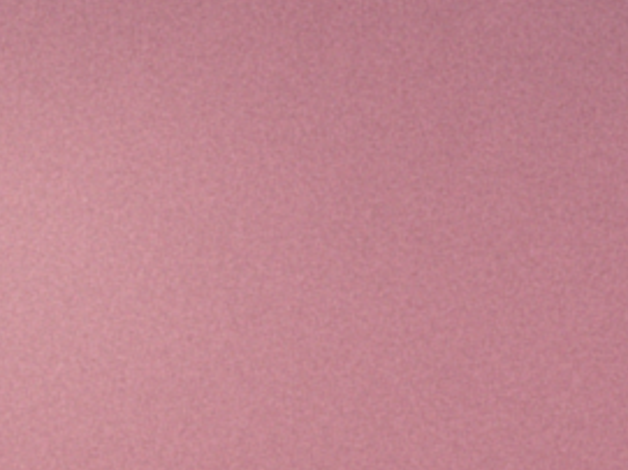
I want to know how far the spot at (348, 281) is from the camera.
The spot at (348, 281) sits about 17.1 centimeters away.
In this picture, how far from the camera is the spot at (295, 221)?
I'd estimate 16.6 centimeters.
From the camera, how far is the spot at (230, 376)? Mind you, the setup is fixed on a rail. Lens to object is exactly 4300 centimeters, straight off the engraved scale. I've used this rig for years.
Roughly 17.5 centimeters. The 4300 centimeters figure must have the wrong number or unit.
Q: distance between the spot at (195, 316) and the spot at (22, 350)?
Roughly 2.8 centimeters.
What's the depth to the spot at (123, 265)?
About 16.6 centimeters from the camera.
